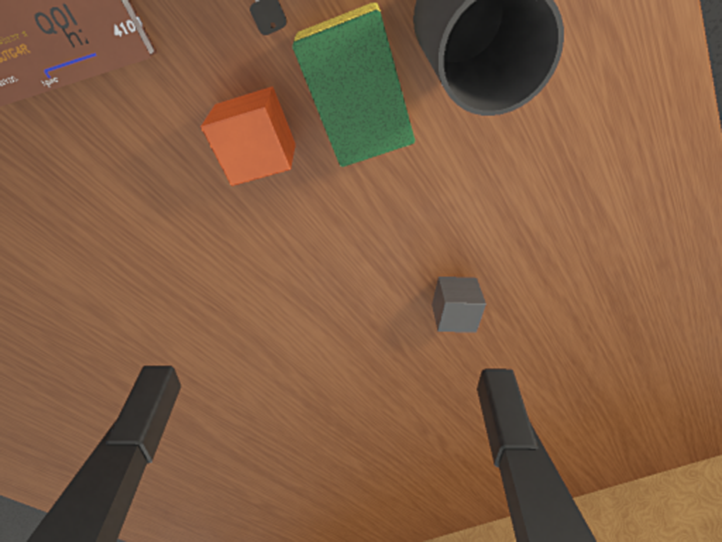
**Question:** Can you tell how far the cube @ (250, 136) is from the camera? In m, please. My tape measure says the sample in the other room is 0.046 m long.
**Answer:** 0.341 m

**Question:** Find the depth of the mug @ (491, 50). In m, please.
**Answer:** 0.342 m

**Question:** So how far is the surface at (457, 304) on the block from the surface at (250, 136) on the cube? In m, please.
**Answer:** 0.264 m

